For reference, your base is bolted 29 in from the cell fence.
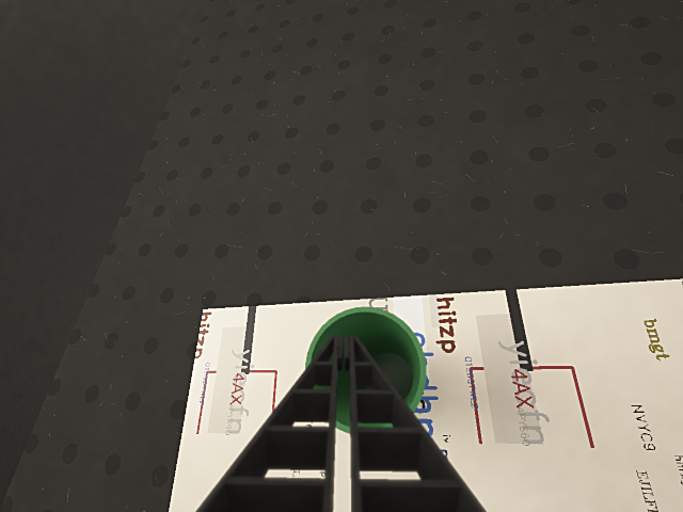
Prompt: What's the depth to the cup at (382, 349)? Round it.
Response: roughly 11 in

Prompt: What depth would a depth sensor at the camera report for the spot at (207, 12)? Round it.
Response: roughly 23 in

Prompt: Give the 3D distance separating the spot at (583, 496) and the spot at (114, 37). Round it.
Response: roughly 118 in

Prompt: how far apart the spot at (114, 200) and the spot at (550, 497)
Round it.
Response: roughly 72 in

